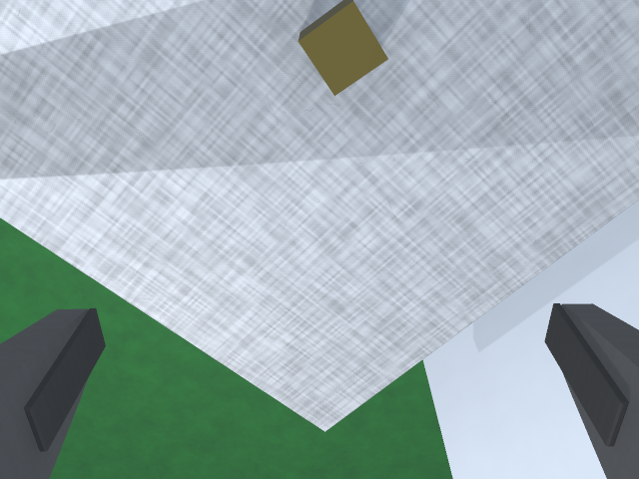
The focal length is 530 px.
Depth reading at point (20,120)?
approximately 0.396 m
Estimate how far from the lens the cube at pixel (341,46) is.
approximately 0.332 m
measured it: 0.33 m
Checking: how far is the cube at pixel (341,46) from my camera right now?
0.33 m
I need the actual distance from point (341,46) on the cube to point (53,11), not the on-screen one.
approximately 0.198 m
